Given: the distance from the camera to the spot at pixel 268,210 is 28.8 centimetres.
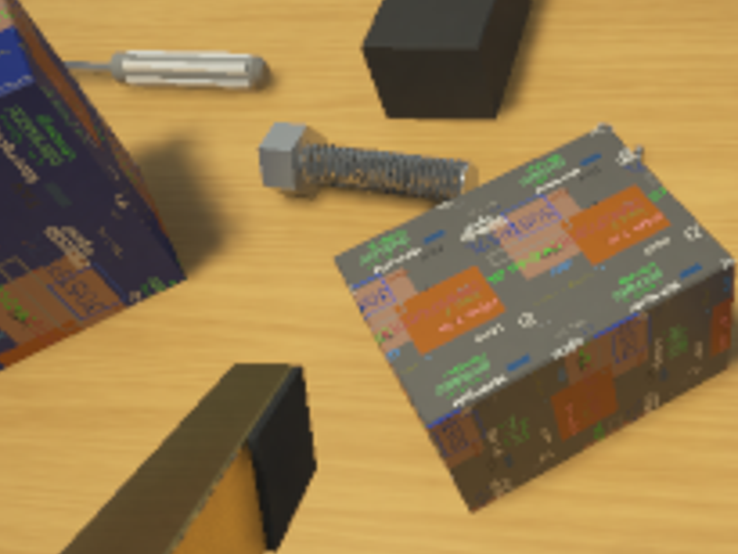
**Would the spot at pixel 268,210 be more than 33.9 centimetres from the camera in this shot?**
No.

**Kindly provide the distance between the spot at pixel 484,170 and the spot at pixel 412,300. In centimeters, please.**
9.5

